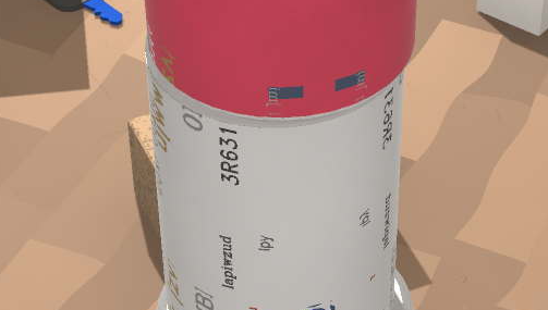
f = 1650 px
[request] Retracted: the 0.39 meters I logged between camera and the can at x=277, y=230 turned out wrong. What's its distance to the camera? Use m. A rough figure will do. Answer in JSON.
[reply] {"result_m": 0.47}
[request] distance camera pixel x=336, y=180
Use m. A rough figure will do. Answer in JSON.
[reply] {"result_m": 0.46}
